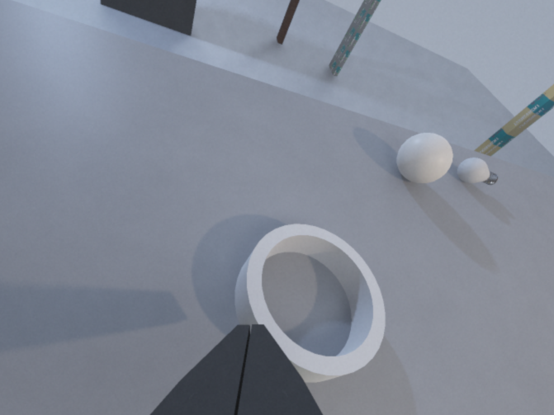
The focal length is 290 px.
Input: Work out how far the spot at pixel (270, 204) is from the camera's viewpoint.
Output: Looks like 23.4 centimetres.
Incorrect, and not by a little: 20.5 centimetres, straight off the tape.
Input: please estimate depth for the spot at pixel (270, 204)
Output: From what you told me, 20.5 centimetres.
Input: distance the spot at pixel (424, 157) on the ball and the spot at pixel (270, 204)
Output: 16.1 centimetres
